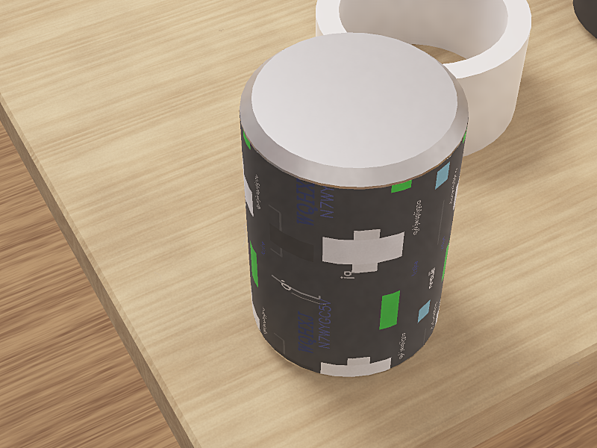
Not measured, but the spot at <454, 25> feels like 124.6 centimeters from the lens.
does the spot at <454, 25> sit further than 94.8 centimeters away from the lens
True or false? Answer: False
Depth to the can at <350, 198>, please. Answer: About 31.2 centimeters.
